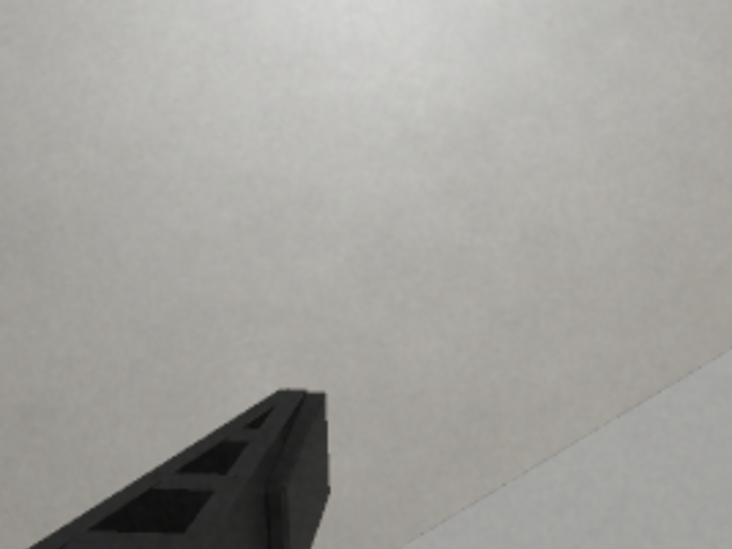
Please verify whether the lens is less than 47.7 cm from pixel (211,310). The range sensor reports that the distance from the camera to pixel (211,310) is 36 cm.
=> yes
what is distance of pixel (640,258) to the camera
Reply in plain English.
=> The camera is 32.9 cm from pixel (640,258).
